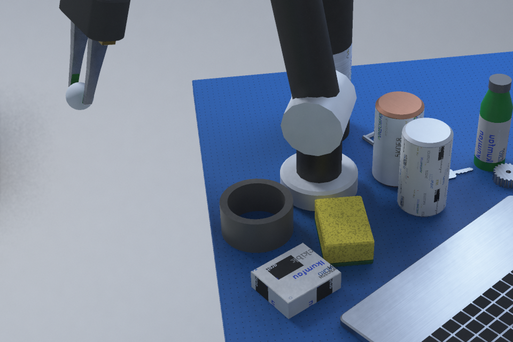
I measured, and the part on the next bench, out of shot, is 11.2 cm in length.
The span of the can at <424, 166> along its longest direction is 13.3 cm.
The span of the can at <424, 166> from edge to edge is 6.5 cm.
